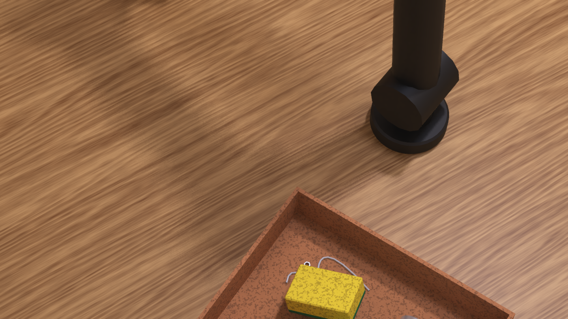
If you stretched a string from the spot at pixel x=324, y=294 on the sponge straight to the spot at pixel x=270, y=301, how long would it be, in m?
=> 0.11 m or so.
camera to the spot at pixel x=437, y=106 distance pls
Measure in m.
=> It's roughly 2.18 m from the lens.
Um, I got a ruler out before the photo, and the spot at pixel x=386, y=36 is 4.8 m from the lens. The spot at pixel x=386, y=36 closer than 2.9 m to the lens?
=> No.
